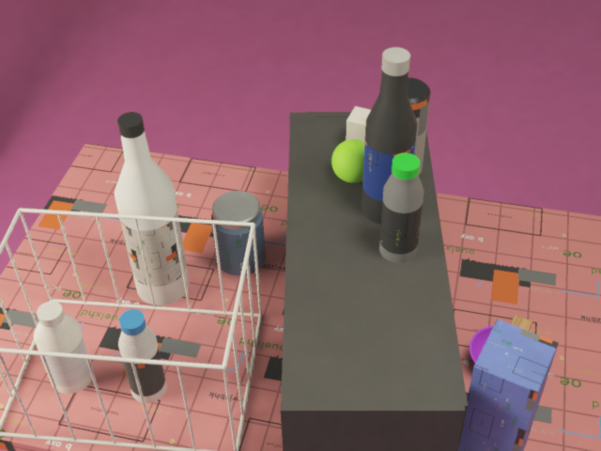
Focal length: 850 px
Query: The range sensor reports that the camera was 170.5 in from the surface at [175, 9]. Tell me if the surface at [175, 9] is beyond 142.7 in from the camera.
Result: yes
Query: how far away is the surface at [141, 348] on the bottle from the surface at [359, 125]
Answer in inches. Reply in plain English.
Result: 20.6 in
